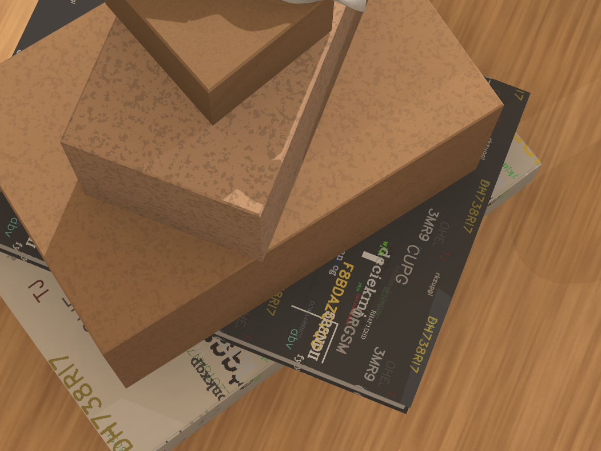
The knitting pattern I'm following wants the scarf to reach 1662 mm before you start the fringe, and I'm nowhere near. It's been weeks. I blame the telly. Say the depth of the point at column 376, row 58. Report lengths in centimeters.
60.3 cm
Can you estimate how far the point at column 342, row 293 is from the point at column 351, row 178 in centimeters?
9.5 cm
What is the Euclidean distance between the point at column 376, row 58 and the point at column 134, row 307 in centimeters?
14.1 cm
